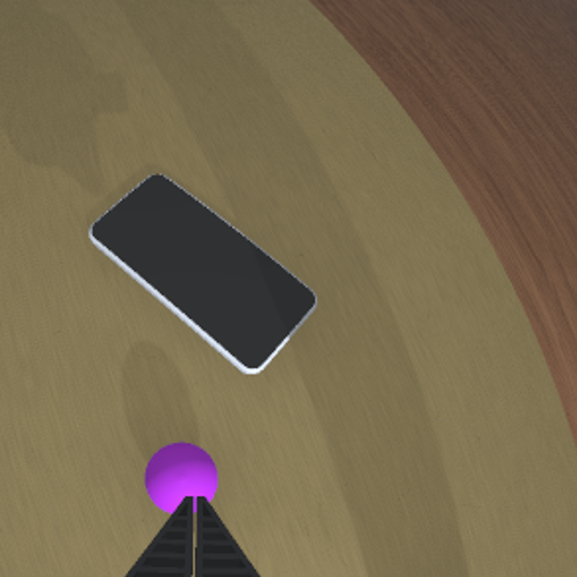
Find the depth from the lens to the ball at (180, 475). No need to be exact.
~8 inches
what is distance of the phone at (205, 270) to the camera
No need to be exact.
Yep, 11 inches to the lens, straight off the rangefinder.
11 inches
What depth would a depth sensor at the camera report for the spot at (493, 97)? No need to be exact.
~59 inches
